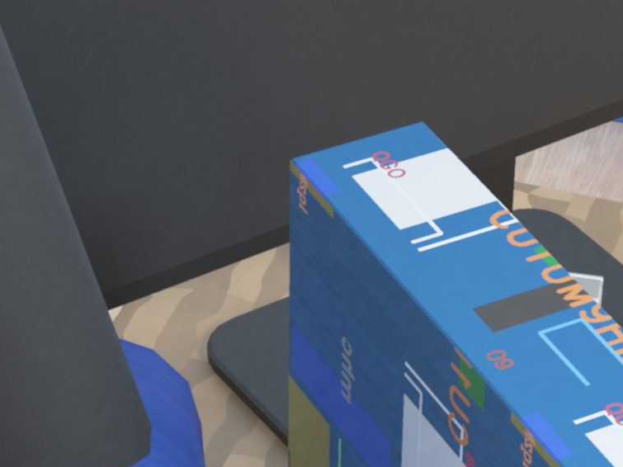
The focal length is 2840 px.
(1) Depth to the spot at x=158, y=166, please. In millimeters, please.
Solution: About 1217 mm.
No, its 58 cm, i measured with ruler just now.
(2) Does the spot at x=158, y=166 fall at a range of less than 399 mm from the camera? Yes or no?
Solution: no
